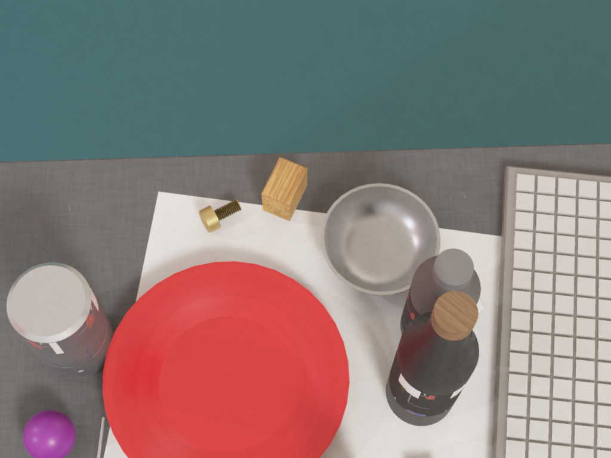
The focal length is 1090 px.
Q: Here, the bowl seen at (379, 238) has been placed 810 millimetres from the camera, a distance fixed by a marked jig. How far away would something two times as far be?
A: That would be 1620 millimetres.
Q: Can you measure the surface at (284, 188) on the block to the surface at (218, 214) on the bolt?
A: The surface at (284, 188) on the block and the surface at (218, 214) on the bolt are 55 millimetres apart.
